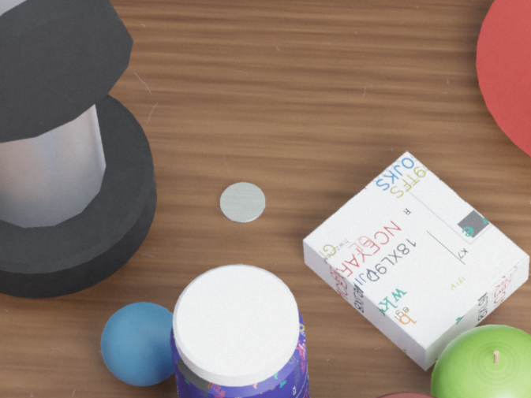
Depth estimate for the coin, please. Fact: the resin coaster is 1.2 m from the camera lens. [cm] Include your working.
Real size ≈ 2.4 cm
Endpoints: (227, 218), (257, 187)
Size in pixels = √((257 − 227)² + (218 − 187)²) = 43 px
Focal length ≈ 2950 px
Distance from the camera = focal length × real size / size in pixels = 2950 × 2.4 / 43 = 164.7 cm
